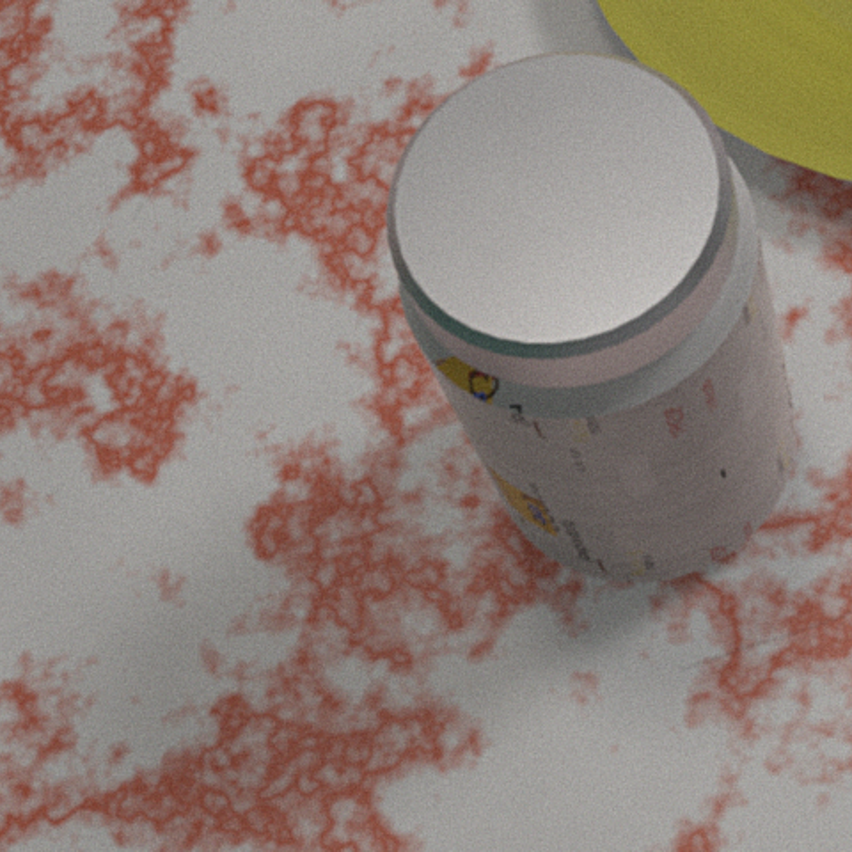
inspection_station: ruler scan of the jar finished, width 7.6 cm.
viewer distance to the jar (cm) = 46.3
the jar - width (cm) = 7.6
